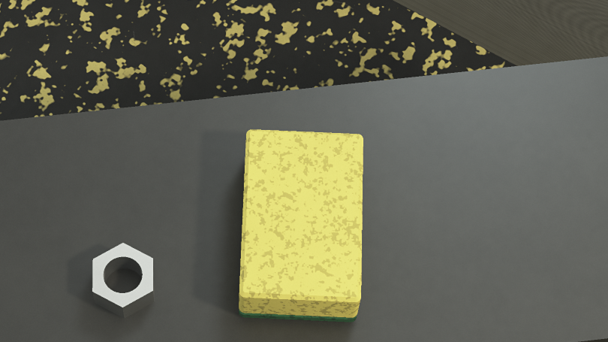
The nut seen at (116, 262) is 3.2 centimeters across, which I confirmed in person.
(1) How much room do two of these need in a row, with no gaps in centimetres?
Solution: Going by the figure you gave, it's 6.4 centimeters.
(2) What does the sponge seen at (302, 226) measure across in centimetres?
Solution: 6.2 centimeters
